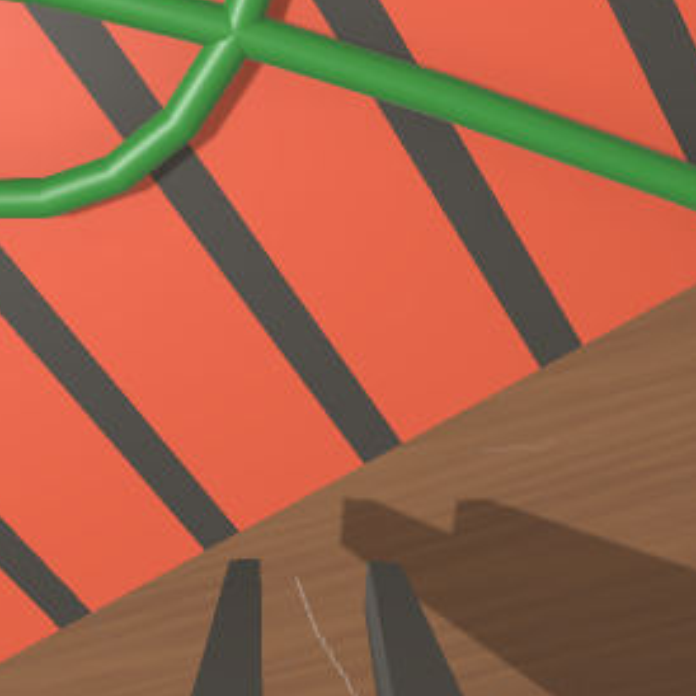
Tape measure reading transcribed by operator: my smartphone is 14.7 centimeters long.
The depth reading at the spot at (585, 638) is 18.9 centimeters.
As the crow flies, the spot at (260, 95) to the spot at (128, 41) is 2.1 centimeters.
